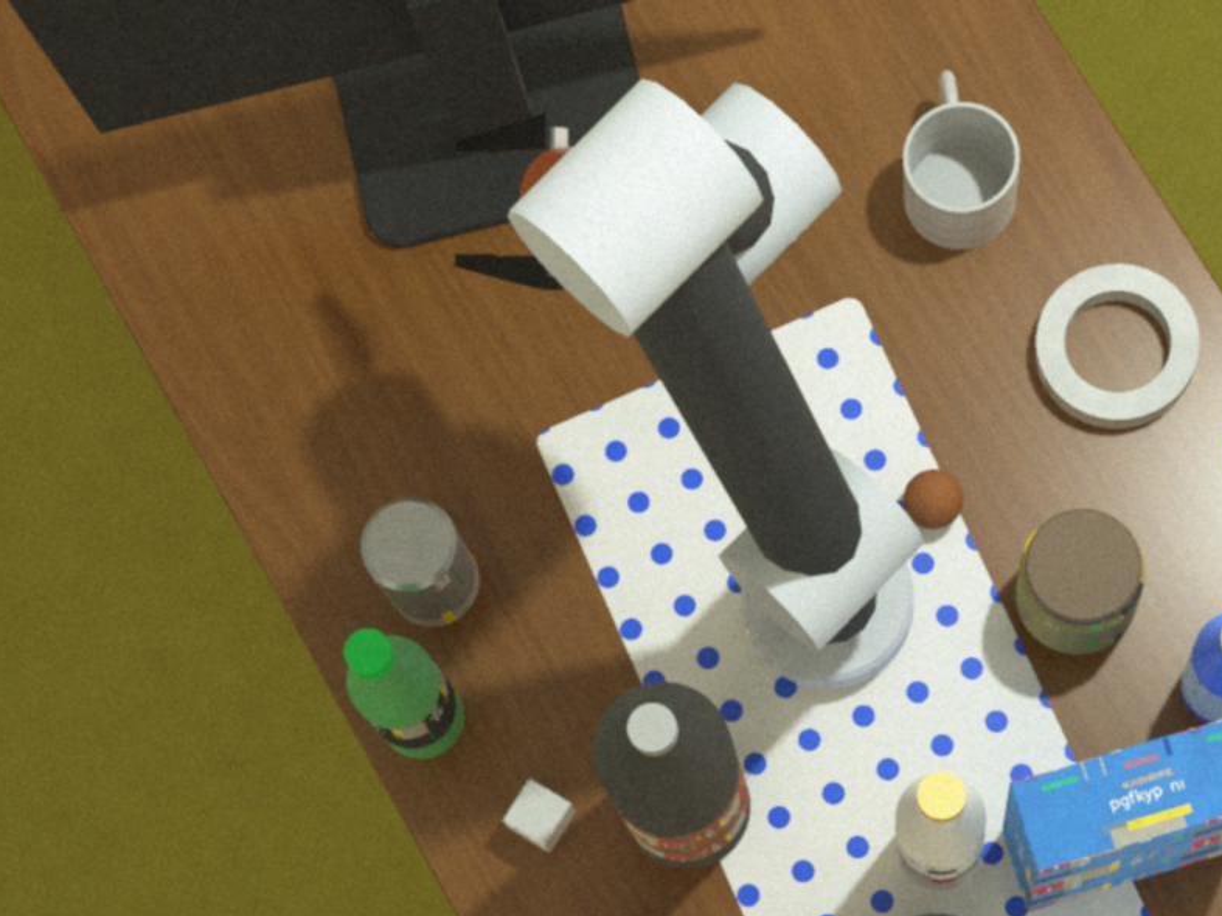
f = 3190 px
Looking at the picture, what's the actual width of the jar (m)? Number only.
0.08
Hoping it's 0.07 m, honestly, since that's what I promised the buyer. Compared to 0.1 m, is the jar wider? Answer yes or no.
No.
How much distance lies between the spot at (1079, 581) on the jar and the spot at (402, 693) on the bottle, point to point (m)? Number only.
0.46
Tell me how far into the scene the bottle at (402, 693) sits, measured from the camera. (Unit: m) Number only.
2.1
